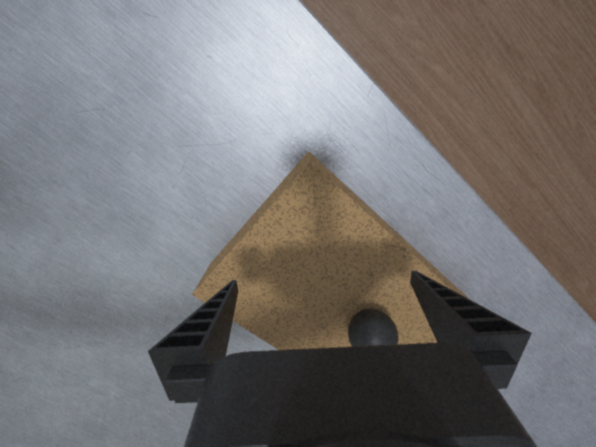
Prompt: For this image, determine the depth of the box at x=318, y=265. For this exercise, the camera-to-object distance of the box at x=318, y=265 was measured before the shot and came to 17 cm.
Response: The answer is 17 cm.

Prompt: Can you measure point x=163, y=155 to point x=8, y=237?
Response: Straight line: 15.2 cm.

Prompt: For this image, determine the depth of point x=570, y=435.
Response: That's 30.3 cm.

